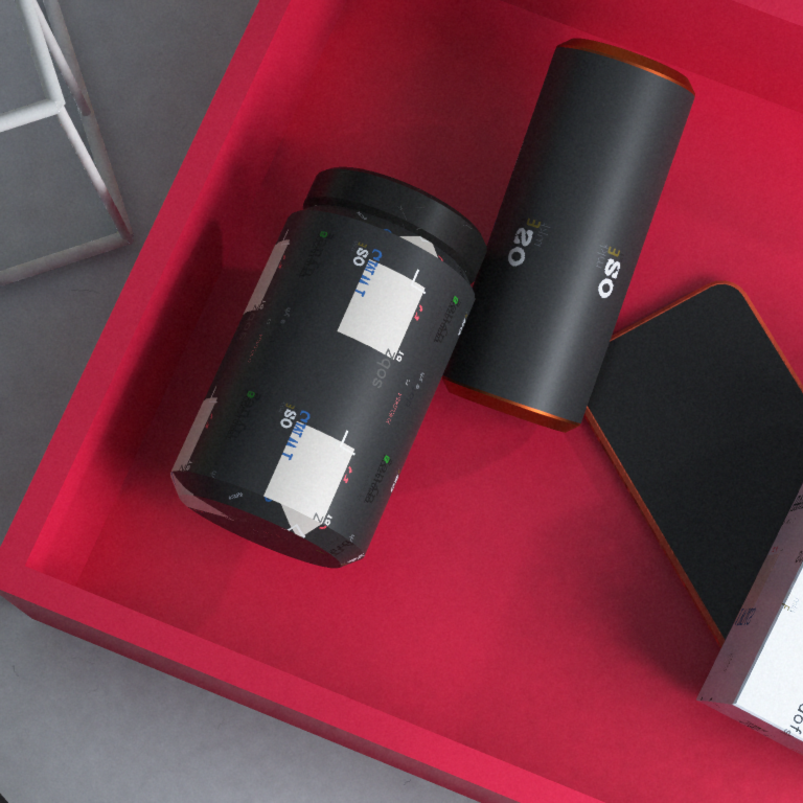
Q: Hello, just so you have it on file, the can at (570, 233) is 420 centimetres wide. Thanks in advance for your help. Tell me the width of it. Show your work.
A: 420 centimetres can't be right, so I'll go by the picture.
Depth: about 77.3 cm
Edges: (500, 208), (638, 256)
Apparent span = sqrt((638 - 500)^2 + (256 - 208)^2) = 146 px
Focal length: about 2180 px
Actual span = depth * apparent span / focal length = 77.3 * 146 / 2180 = 5.2 cm
